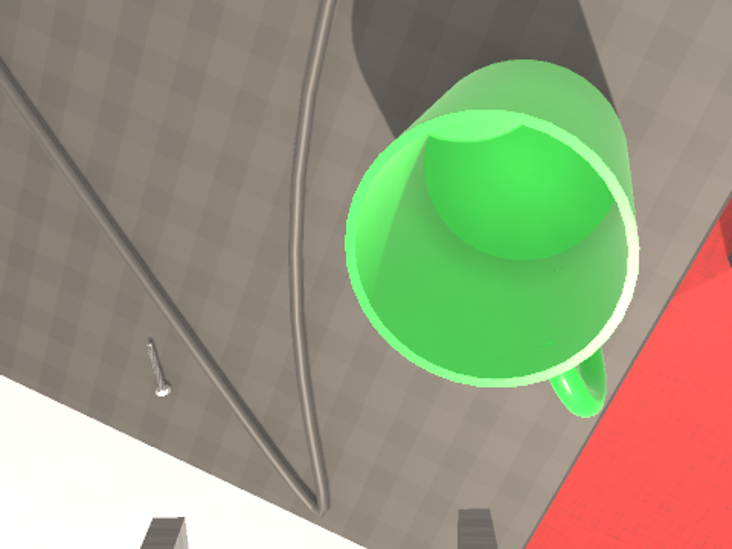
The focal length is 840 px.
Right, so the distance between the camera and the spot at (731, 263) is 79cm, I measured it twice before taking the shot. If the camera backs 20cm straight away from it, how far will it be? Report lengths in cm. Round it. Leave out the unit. 99
